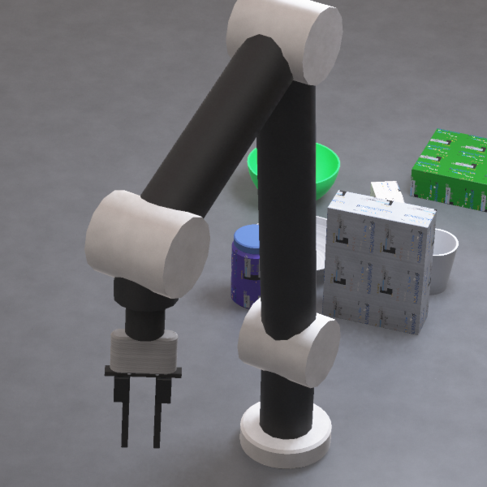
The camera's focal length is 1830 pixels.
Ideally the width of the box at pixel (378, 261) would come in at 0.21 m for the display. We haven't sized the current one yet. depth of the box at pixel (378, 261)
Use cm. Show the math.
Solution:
True size ≈ 17.0 cm
Opposite edges: (324, 257), (431, 267)
Size in the image = √((431 - 324)² + (267 - 257)²) = 107 px
Distance = focal length · true size / size in the image = 1830 · 17.0 / 107 = 290.7 cm
